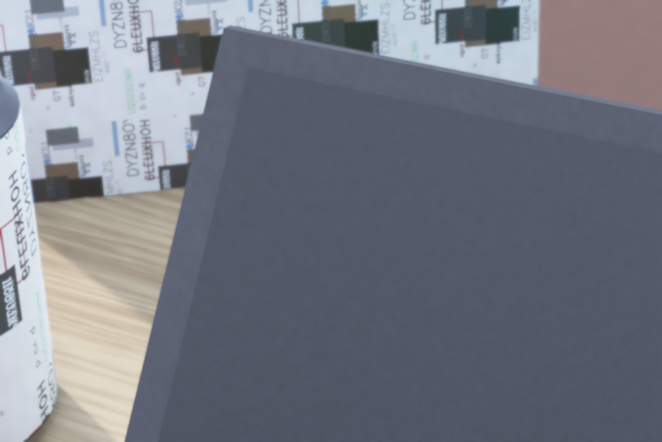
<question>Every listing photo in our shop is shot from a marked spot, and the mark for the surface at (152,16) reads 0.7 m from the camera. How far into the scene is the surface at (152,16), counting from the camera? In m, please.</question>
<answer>0.7 m</answer>
